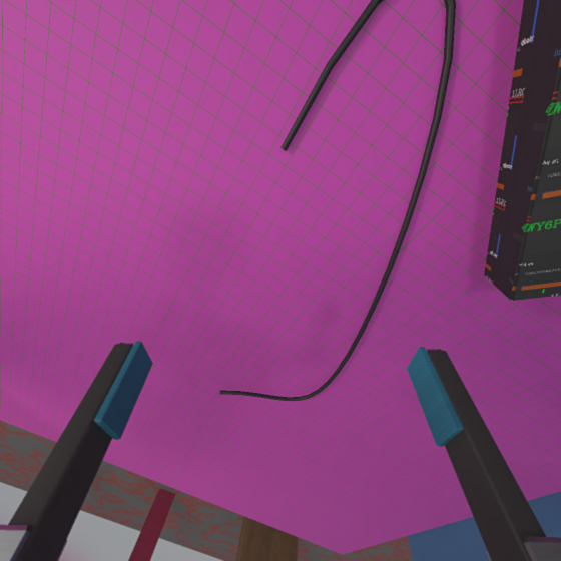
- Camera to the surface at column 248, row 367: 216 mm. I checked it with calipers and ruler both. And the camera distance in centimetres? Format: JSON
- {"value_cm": 21.6}
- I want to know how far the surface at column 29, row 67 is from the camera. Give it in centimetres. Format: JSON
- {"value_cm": 12.6}
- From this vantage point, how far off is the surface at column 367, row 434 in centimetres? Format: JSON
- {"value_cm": 24.4}
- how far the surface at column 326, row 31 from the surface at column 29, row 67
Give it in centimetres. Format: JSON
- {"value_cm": 13.9}
